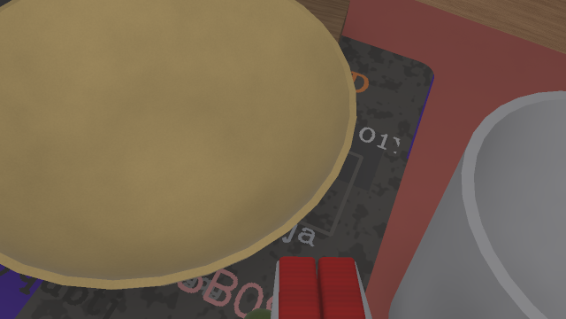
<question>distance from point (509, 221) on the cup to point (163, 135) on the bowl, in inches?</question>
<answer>6.6 inches</answer>
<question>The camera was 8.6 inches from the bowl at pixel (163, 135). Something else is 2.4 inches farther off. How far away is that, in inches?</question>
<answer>11 inches</answer>
